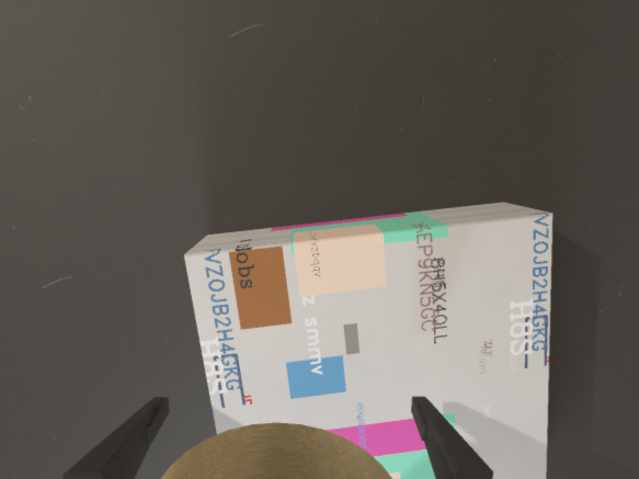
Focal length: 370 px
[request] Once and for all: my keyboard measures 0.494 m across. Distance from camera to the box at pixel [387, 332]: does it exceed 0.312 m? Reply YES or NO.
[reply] NO
